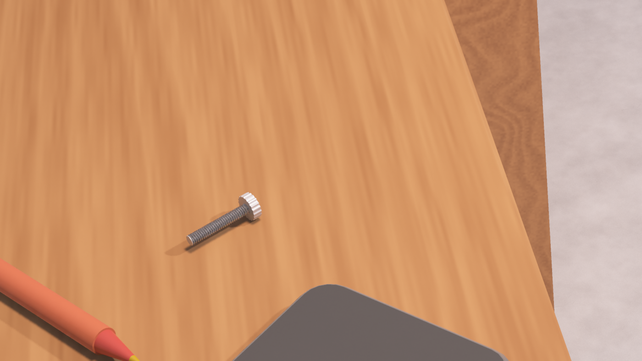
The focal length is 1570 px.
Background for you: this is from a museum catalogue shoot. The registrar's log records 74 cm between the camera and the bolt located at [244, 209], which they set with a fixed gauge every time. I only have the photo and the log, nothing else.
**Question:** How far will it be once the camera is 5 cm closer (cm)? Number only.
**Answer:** 69

